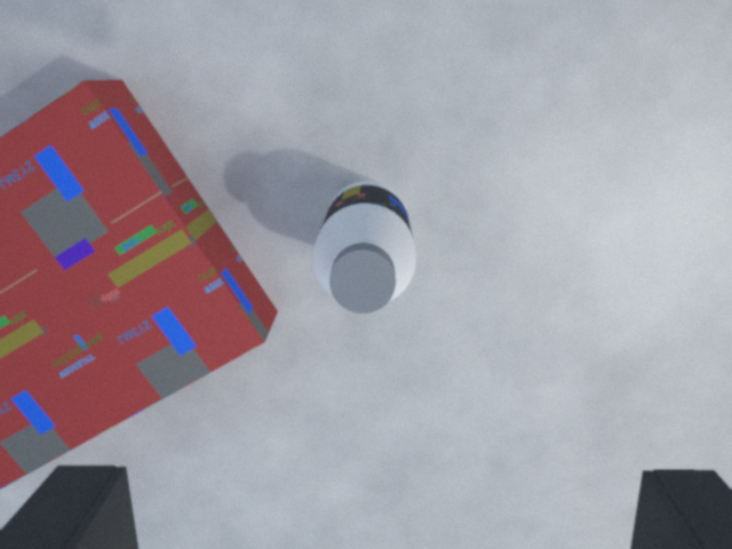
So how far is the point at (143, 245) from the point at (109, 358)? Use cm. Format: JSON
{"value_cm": 7.5}

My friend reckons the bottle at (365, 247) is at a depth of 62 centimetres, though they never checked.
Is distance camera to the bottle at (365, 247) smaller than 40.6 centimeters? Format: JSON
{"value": true}

